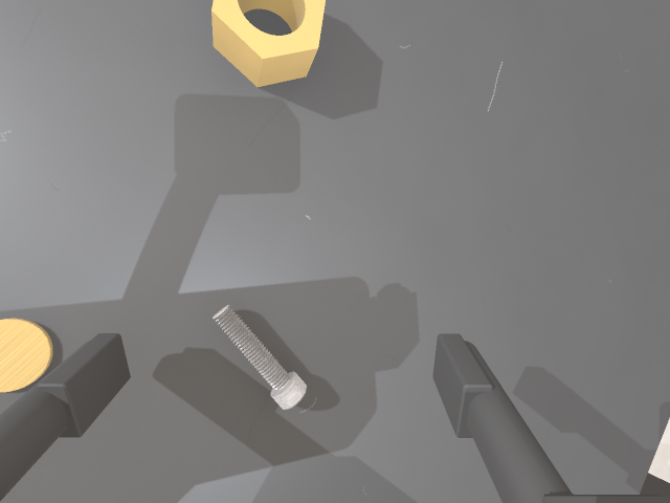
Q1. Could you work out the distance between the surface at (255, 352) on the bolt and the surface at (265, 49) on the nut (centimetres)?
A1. approx 11 cm

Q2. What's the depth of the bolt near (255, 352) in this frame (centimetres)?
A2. Depth: 12.7 cm.

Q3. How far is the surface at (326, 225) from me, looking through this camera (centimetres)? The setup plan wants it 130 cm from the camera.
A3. About 14.8 cm from the camera.

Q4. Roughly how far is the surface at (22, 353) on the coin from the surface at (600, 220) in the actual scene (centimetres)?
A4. They're about 27.7 cm apart.

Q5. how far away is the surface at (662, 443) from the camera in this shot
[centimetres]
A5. I'd say 152.4 cm.

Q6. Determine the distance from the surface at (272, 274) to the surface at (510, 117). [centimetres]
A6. I get 15 cm.

